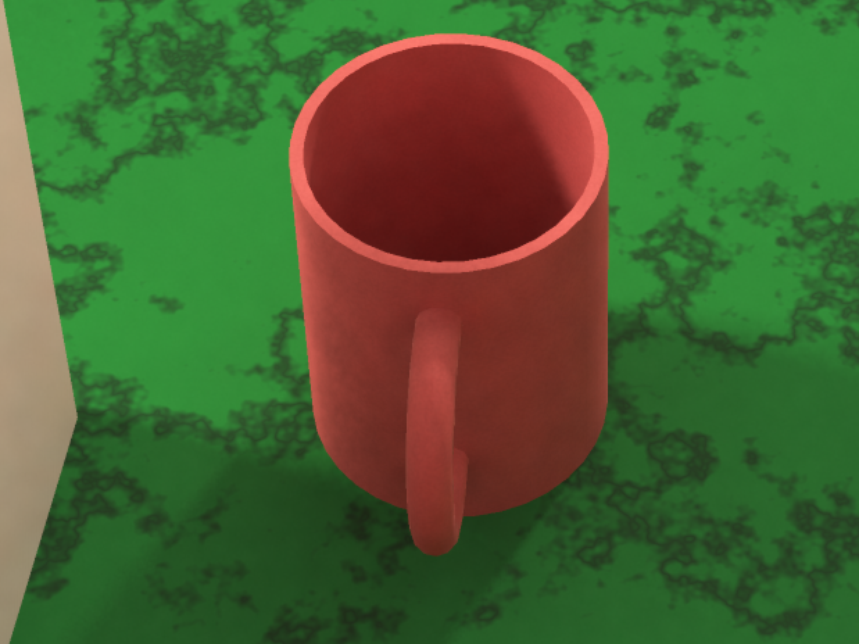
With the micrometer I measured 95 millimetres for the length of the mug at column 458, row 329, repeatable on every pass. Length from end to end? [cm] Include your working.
True span ≈ 9.5 cm (your figure)
So the length is 9.5 cm.
